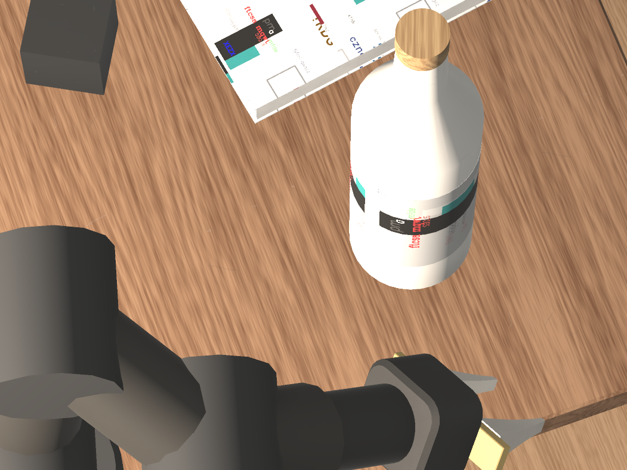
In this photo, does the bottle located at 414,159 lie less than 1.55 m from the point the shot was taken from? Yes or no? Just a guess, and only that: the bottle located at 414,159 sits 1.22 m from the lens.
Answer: No
